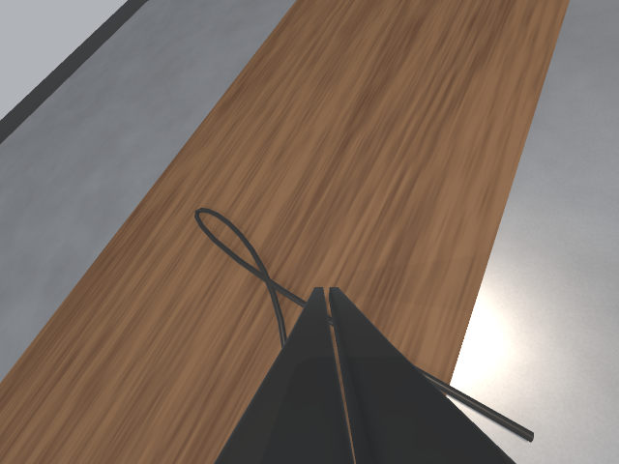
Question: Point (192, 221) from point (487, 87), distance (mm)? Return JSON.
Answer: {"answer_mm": 211}

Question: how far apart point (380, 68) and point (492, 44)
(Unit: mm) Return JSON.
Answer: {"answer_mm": 72}

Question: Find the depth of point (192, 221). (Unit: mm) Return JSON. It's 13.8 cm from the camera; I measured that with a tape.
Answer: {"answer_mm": 138}

